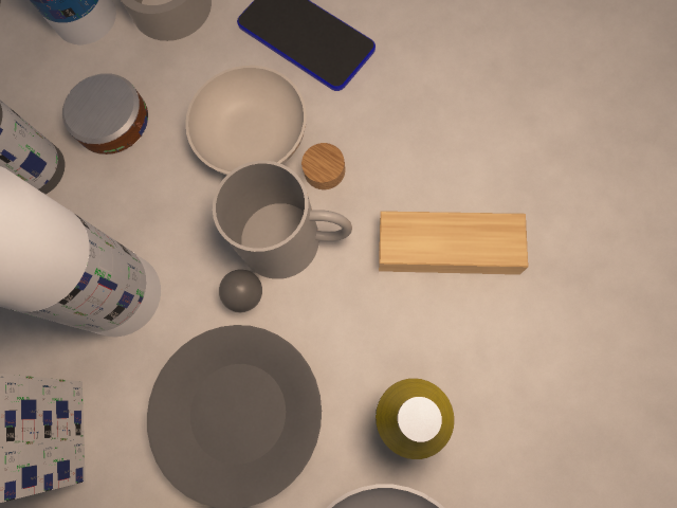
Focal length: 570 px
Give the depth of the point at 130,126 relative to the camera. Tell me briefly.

Approximately 60.9 cm.

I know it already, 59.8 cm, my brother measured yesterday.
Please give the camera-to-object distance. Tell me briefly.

It's 59.8 cm away.

